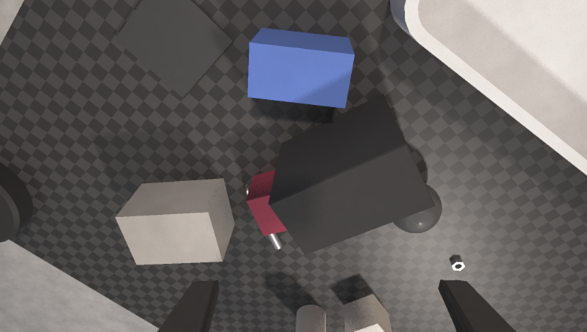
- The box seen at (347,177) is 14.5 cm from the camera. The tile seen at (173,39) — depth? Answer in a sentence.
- The tile seen at (173,39) has a depth from the camera of 17.9 cm.
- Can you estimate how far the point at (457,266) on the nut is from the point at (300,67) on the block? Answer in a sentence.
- The Euclidean distance from the point at (300,67) on the block to the point at (457,266) on the nut measures 18.1 cm.
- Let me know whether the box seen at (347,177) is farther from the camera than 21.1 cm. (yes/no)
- no
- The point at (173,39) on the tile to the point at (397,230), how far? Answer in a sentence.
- Going straight from the point at (173,39) on the tile to the point at (397,230) covers 17.4 cm.
